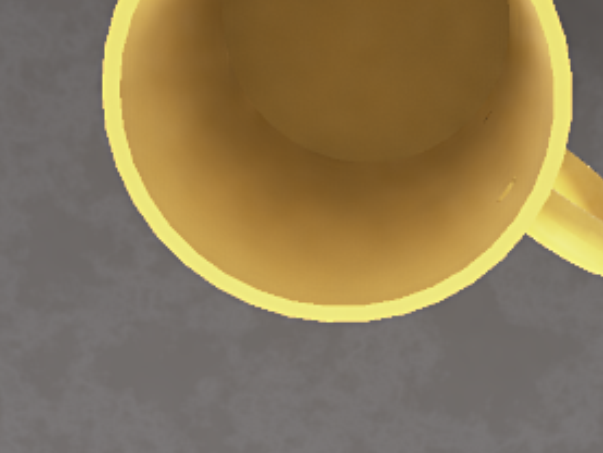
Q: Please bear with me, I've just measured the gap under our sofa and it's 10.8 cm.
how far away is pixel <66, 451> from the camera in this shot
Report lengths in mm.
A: Close to 346 millimeters.
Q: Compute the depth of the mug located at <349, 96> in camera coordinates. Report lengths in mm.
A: Roughly 301 millimeters.
